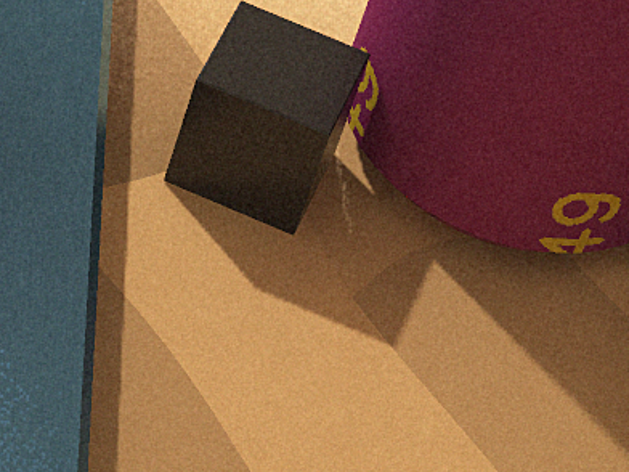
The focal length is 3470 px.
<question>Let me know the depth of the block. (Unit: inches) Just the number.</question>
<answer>23.1</answer>
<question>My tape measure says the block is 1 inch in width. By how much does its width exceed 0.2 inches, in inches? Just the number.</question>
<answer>0.8</answer>
